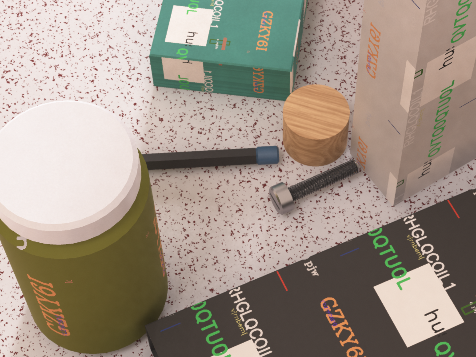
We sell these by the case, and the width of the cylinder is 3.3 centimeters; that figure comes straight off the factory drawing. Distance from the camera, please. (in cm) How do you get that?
Real size ≈ 3.3 cm (given)
Opposite edges: (282, 125), (348, 125)
Apparent size = 348 - 282 = 66 px
Focal length ≈ 1180 px
Distance from the camera = focal length * real size / apparent size = 1180 * 3.3 / 66 = 59.0 cm
